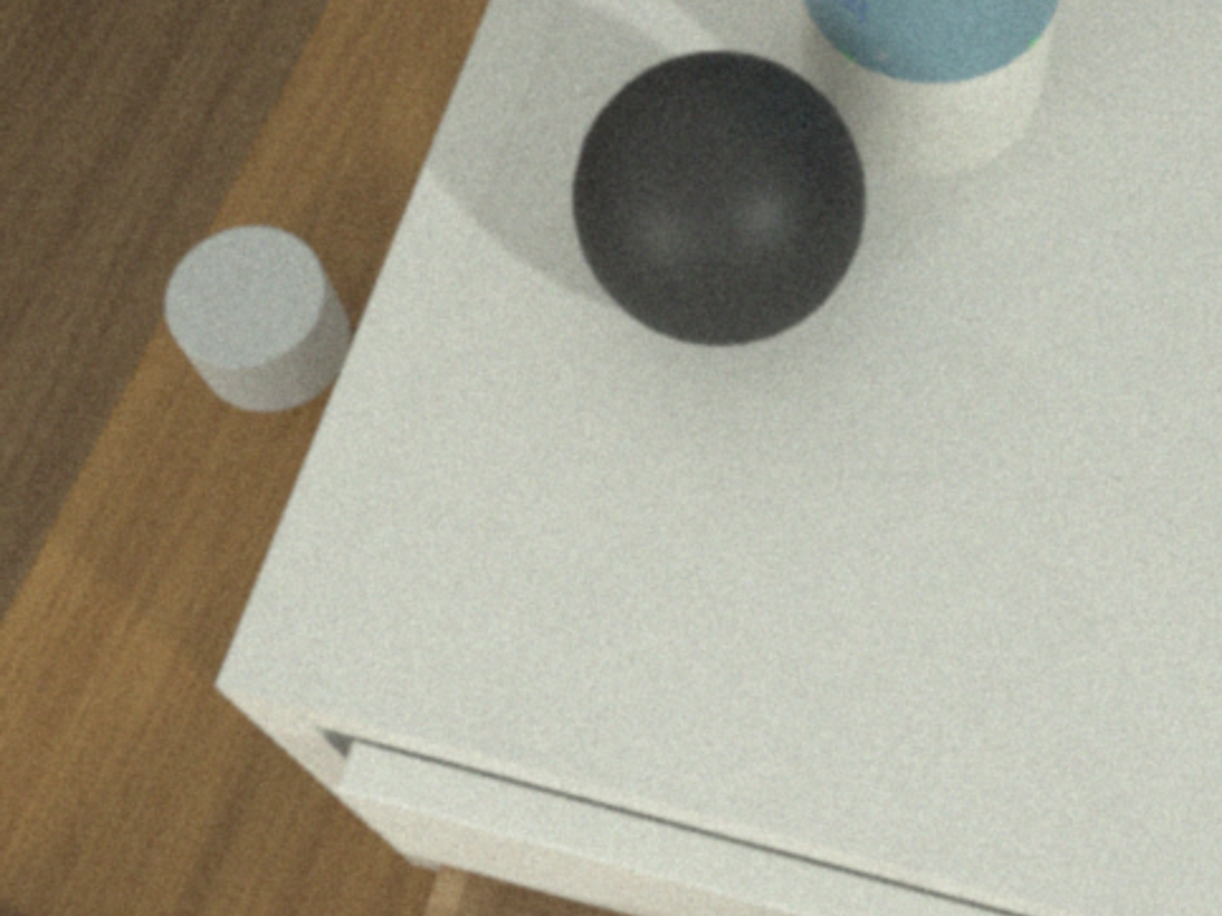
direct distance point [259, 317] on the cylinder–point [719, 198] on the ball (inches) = 12
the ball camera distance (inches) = 14.8
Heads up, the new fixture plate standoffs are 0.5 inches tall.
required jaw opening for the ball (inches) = 2.5
